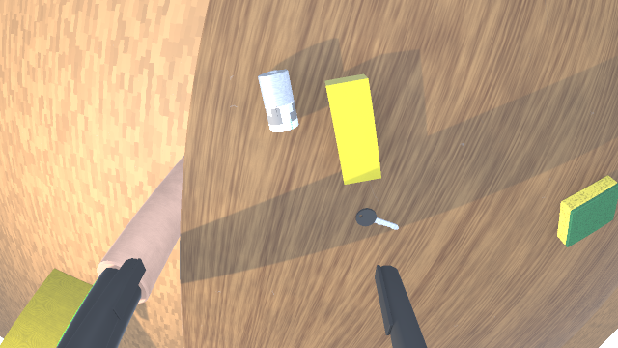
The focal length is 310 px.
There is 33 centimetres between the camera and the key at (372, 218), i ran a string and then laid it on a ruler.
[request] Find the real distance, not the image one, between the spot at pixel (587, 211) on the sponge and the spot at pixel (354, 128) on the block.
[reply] About 35 centimetres
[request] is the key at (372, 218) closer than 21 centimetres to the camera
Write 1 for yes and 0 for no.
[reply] 0
